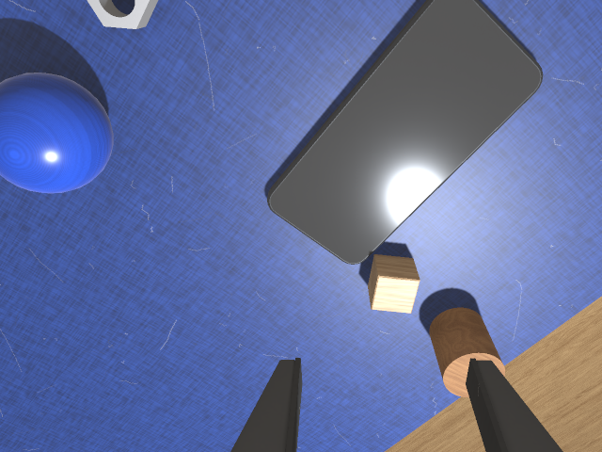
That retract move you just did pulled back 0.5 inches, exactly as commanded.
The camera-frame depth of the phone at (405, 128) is 9.4 inches.
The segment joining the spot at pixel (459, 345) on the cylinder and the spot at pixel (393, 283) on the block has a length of 2.3 inches.
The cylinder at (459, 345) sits 10.8 inches from the camera.
